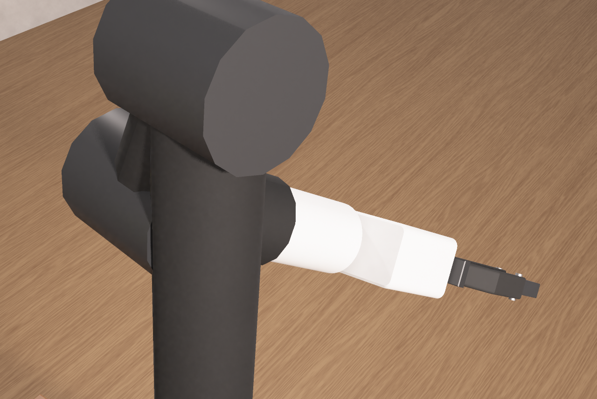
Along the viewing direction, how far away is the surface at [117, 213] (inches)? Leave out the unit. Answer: 14.7
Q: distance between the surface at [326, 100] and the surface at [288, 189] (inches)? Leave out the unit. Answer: 90.3
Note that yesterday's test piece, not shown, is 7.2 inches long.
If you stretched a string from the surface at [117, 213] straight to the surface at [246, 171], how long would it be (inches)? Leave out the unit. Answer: 3.3
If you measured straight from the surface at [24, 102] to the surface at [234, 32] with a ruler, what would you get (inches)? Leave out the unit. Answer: 106.1
